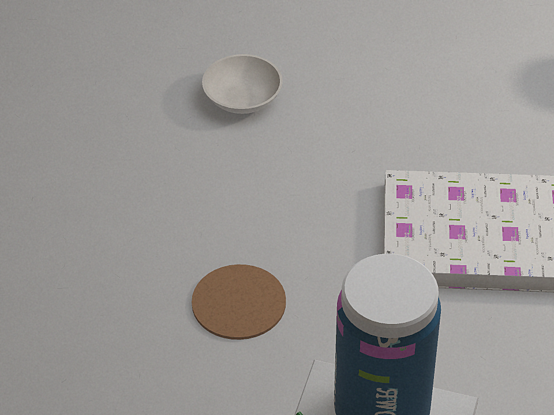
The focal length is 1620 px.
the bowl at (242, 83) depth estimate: 184 centimetres
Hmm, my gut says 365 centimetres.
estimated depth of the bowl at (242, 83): 184 centimetres
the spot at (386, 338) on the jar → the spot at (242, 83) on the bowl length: 78 centimetres
